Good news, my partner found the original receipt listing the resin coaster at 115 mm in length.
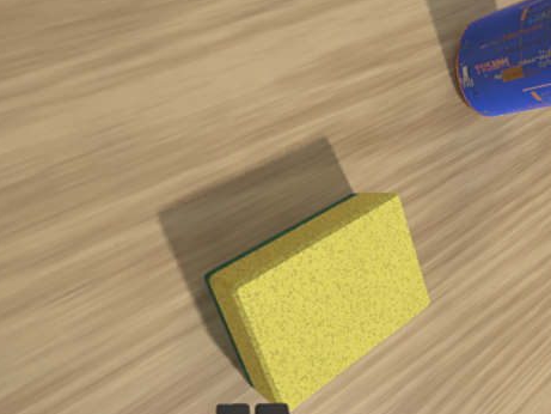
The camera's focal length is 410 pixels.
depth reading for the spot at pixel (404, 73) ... 267 mm.
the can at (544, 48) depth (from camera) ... 242 mm.
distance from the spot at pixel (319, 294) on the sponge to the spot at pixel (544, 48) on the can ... 183 mm.
